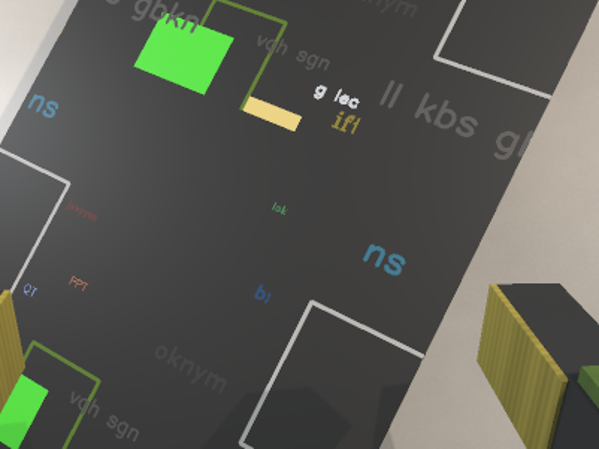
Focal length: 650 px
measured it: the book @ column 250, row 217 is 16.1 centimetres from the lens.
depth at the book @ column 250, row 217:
16.1 centimetres.
